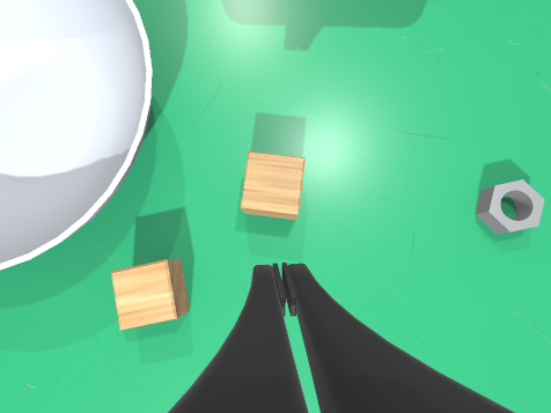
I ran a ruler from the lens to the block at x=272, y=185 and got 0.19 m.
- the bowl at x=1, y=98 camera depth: 0.22 m.
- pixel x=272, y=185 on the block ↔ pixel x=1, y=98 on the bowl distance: 0.19 m.
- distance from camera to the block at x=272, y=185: 0.19 m.
